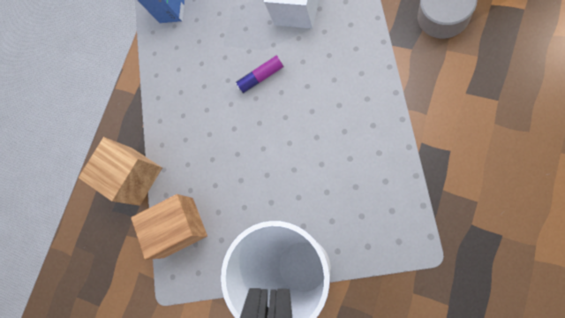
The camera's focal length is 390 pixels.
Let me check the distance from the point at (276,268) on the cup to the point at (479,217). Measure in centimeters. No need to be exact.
18 cm.

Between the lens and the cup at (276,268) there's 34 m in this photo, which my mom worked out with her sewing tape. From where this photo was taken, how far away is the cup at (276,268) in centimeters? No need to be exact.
That 34 m doesn't fit this picture. I'd estimate 34 cm.

